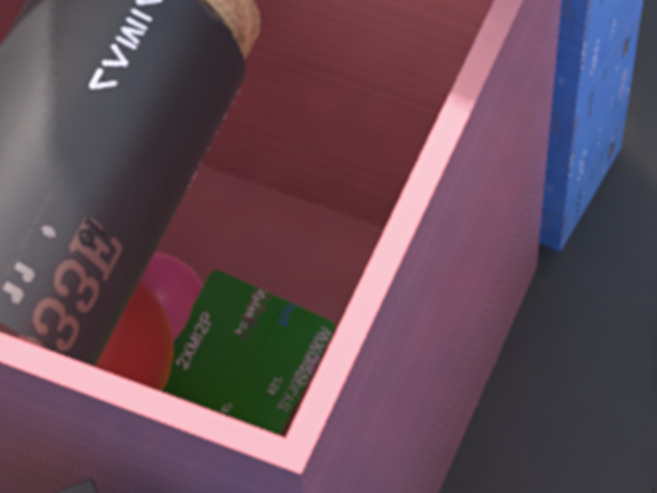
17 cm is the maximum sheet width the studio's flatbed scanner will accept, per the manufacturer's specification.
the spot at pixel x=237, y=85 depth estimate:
70 cm
